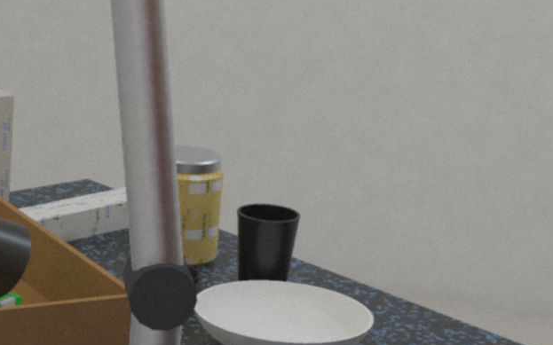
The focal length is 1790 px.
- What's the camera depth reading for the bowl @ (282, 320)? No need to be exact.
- Maybe 1.9 m.
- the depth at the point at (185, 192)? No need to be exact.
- Roughly 2.1 m.
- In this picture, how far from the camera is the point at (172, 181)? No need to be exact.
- Around 1.4 m.
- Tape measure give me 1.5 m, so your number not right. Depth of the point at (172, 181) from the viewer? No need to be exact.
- That's given as 1.5 m.
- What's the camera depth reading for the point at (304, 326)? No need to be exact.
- Depth: 2.1 m.
